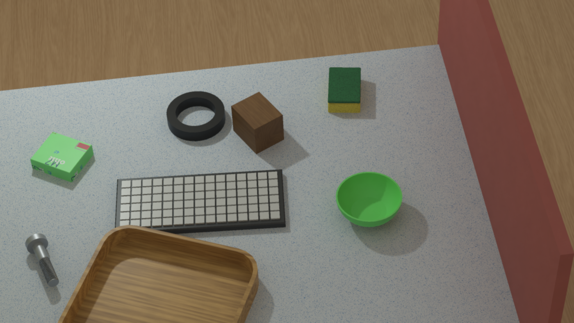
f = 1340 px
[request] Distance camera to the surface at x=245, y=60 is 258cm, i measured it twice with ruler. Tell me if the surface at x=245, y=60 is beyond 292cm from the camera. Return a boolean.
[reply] False
